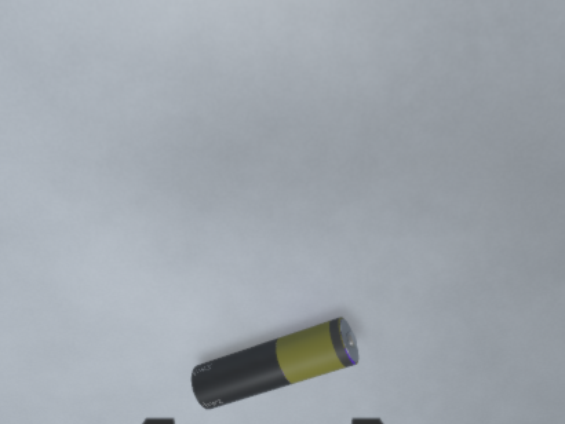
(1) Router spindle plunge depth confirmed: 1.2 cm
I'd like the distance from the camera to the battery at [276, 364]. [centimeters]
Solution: 17.5 centimetres.
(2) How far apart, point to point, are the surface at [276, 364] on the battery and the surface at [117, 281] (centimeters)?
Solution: 5.1 centimetres.
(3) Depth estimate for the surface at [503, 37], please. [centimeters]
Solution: 13 centimetres.
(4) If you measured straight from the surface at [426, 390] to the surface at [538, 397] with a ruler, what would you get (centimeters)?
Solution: 3.7 centimetres.
